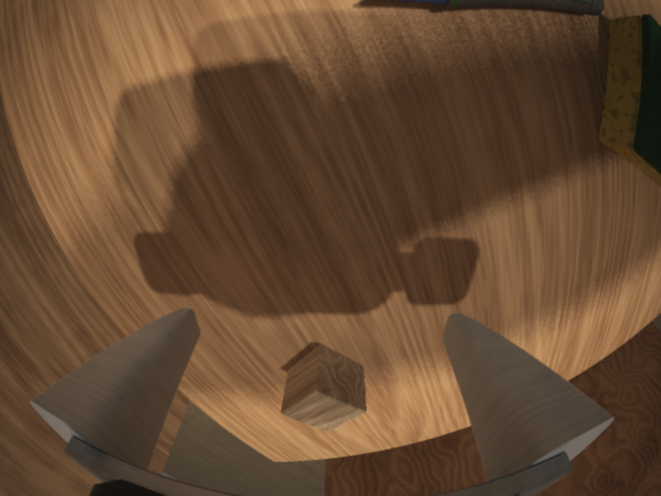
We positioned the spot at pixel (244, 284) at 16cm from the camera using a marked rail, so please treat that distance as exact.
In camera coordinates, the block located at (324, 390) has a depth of 15cm.
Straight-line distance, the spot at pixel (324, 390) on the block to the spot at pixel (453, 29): 20.3cm.
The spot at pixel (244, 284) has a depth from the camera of 16cm.
